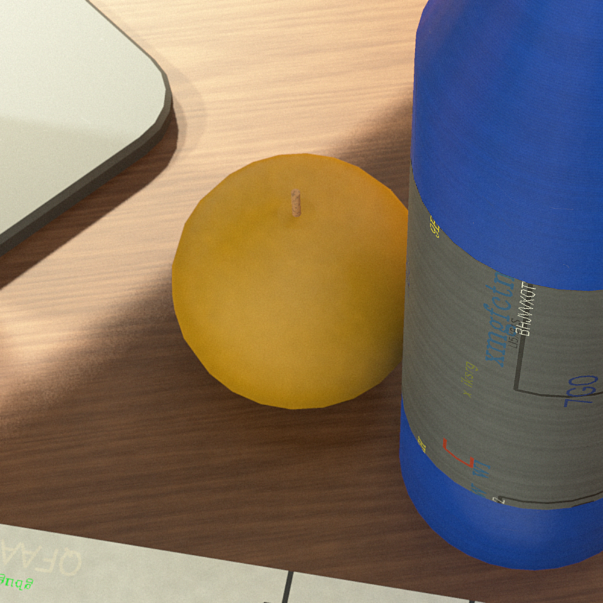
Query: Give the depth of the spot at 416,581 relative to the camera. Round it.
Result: Approximately 0.53 m.
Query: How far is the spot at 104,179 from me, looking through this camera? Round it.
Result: 0.61 m from the camera.
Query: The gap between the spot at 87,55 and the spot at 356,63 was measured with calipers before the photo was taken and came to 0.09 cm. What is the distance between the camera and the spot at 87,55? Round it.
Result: Approximately 0.63 m.
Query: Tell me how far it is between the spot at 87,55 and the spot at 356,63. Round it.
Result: That 0.09 cm doesn't fit this picture. I'd estimate 0.09 m.
